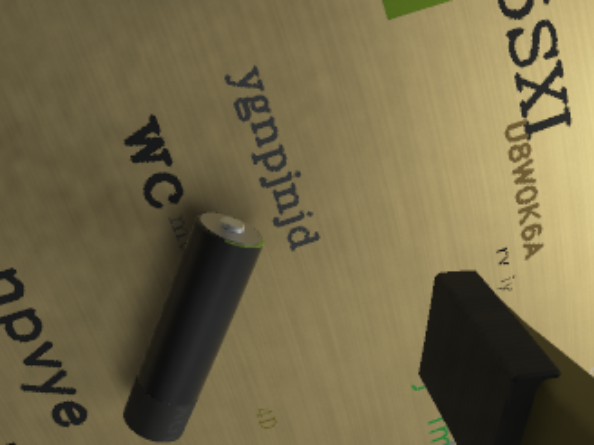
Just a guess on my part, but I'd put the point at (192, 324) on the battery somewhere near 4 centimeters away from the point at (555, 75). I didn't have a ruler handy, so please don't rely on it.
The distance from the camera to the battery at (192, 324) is 14 centimeters.
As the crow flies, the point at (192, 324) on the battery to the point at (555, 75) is 9 centimeters.
